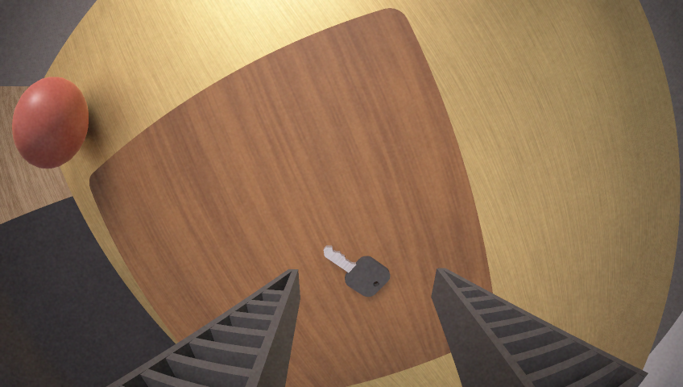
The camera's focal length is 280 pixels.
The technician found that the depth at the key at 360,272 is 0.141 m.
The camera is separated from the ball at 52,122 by 0.084 m.
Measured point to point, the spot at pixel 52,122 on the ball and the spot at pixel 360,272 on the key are 0.189 m apart.
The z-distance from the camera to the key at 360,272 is 0.141 m.
